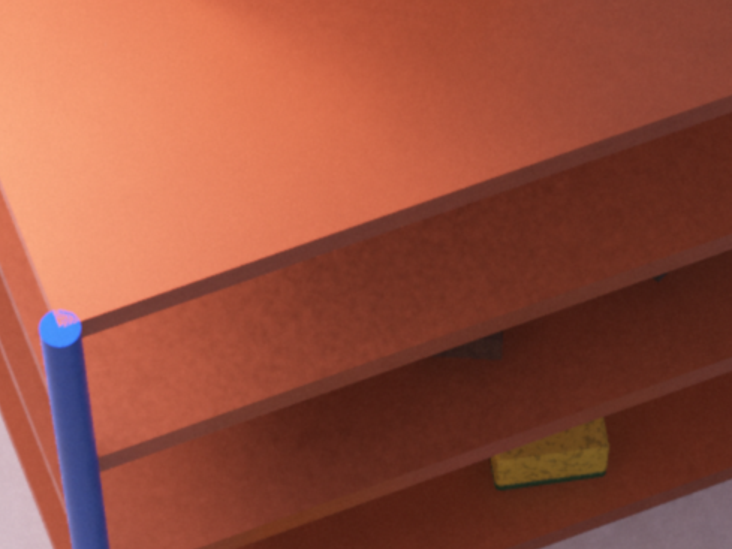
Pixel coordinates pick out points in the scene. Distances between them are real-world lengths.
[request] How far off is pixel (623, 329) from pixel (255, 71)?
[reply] About 33 cm
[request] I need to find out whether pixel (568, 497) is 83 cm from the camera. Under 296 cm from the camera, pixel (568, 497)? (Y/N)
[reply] Y
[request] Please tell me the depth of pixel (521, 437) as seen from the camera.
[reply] About 222 cm
